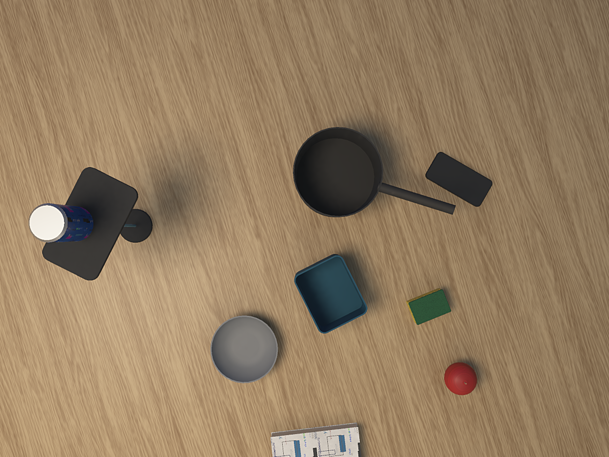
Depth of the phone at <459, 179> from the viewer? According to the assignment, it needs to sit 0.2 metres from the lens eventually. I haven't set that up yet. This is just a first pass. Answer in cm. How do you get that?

True size ≈ 15.1 cm
Edge pixels: (431, 163), (486, 195)
Size in pixels = sqrt((486 - 431)^2 + (195 - 163)^2) = 64 px
Focal length ≈ 550 px
Distance = focal length * true size / size in pixels = 550 * 15.1 / 64 = 129.8 cm
